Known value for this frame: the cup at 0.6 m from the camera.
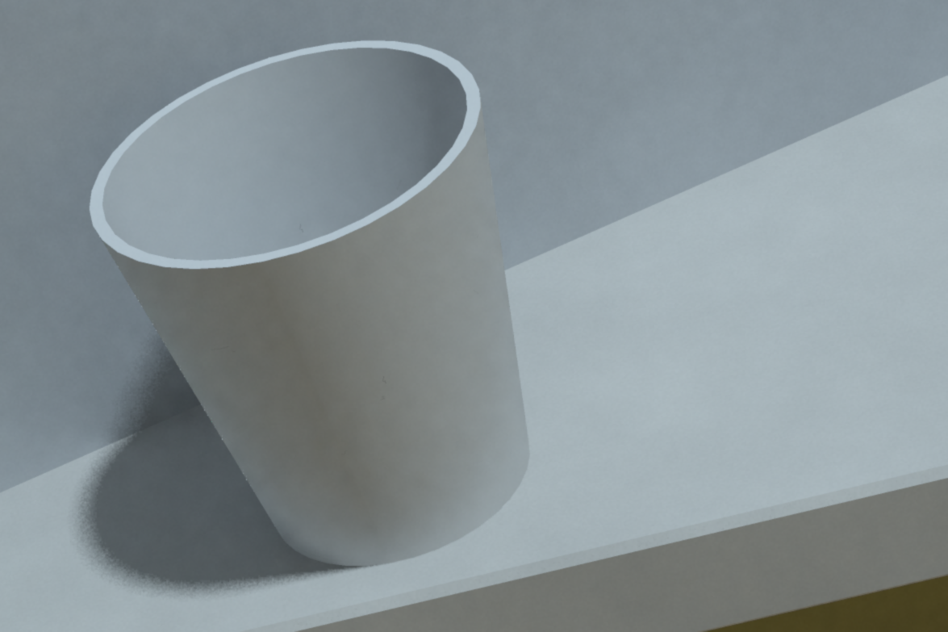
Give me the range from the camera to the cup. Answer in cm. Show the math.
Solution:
Distance = 60.0 cm (given)
There's nothing to calculate: the depth is 60.0 cm.
